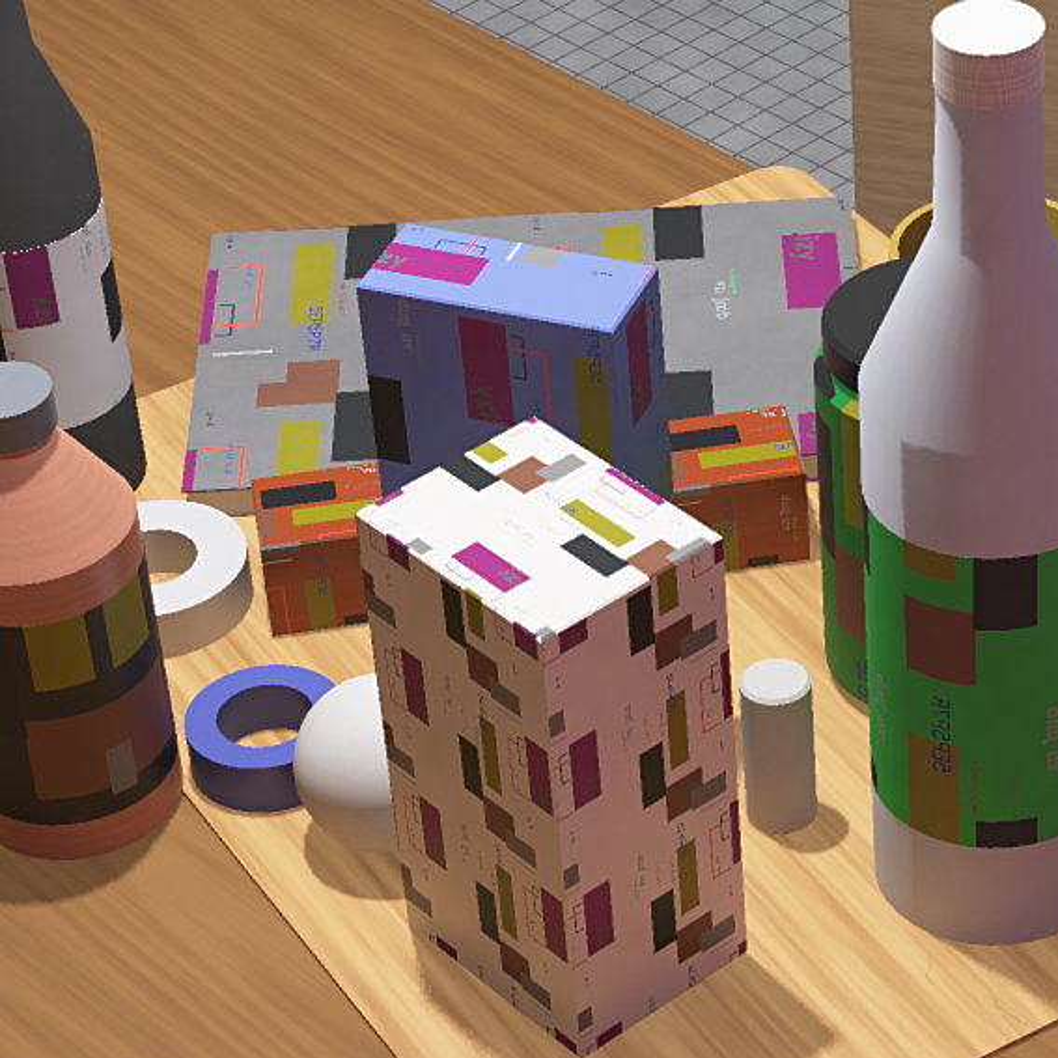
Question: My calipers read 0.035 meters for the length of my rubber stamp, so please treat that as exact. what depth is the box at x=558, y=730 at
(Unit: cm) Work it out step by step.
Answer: Real span ≈ 18.7 cm
Opposite edges: (525, 423), (605, 1041)
Span in pixels = √((605 - 525)² + (1041 - 423)²) = 623 px
Focal length ≈ 3920 px
Distance from the camera = focal length · real span / span in pixels = 3920 · 18.7 / 623 = 117.7 cm
